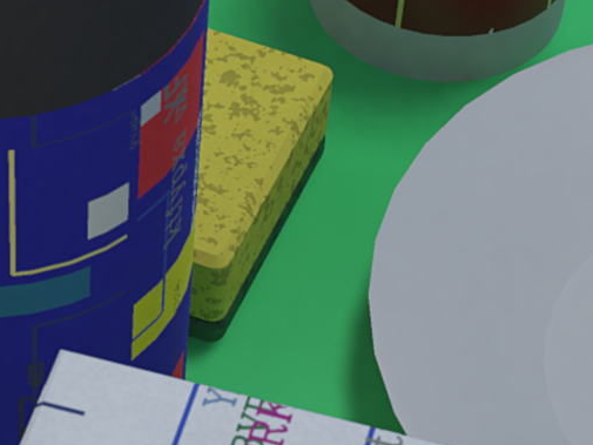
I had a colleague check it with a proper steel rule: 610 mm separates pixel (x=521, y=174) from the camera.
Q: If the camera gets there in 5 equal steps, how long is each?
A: 122 mm.
